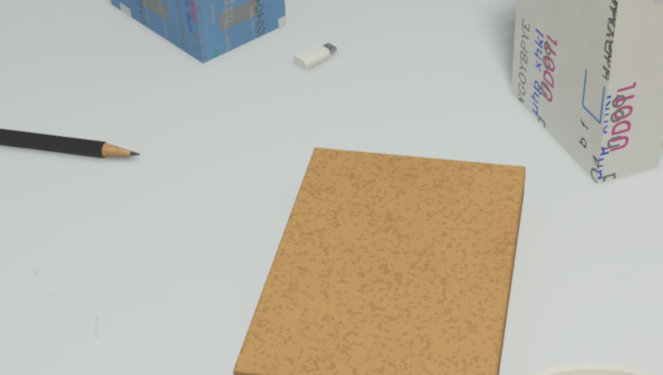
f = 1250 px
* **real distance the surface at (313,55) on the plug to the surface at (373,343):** 25 centimetres
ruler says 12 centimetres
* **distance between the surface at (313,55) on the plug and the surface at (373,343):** 12 centimetres
